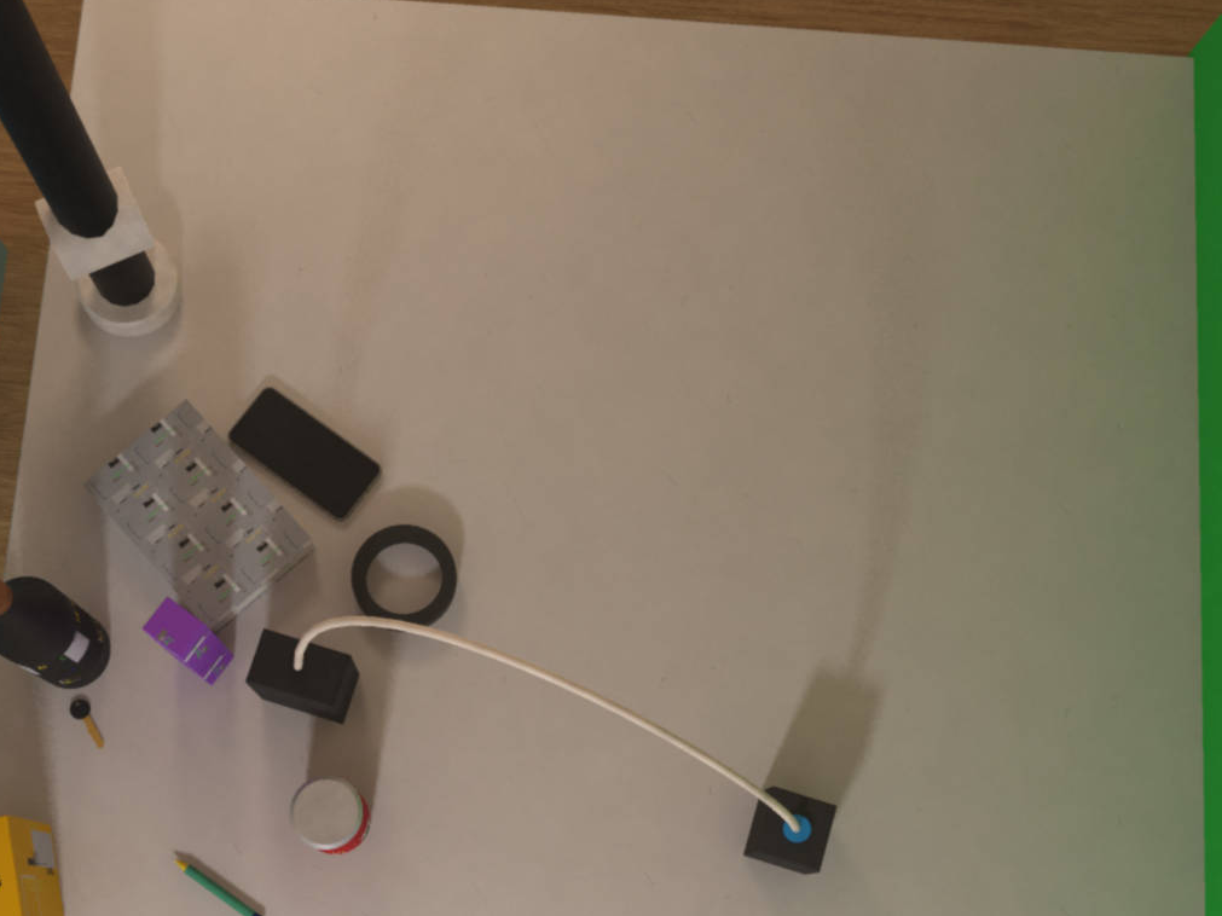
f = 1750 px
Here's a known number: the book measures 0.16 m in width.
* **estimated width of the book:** 0.16 m
